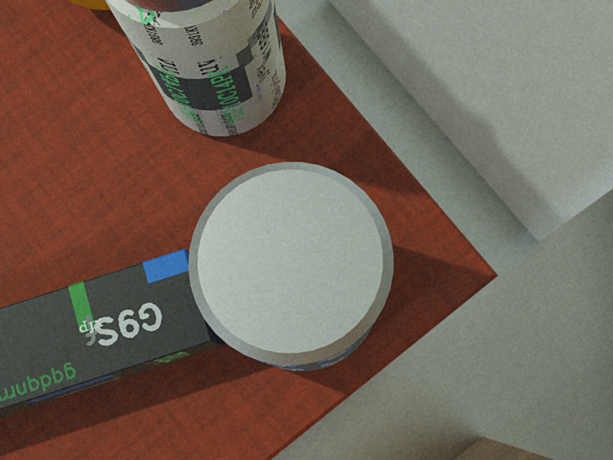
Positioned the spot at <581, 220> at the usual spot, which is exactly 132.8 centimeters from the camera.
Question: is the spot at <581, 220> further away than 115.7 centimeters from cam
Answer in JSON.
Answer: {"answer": true}

